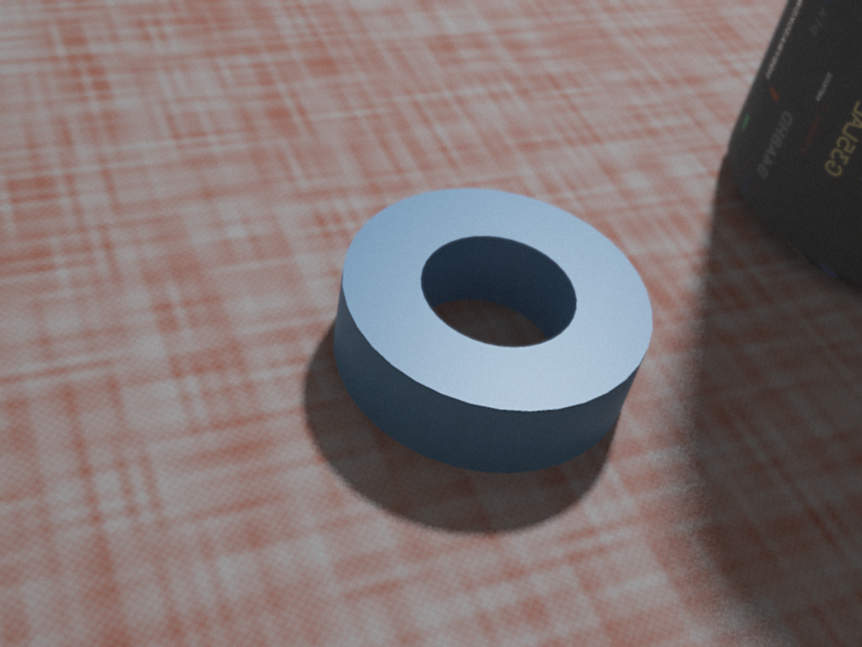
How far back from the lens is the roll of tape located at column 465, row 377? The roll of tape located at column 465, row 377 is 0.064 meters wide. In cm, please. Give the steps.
True size = 6.4 cm (given)
Edges: (338, 301), (641, 361)
Apparent size = sqrt((641 - 338)**2 + (361 - 301)**2) = 309 px
Focal length ~ 1110 px
Depth = focal length * true size / apparent size = 1110 * 6.4 / 309 = 23.0 cm
